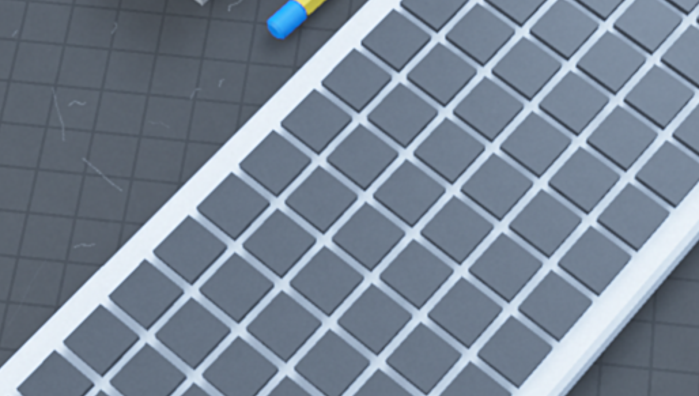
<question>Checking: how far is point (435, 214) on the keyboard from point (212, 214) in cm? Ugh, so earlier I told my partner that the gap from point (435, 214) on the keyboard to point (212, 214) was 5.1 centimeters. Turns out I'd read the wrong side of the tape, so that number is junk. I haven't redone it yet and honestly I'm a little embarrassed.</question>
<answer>6.8 centimetres.</answer>
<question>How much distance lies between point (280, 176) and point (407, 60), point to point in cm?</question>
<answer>5.6 centimetres.</answer>
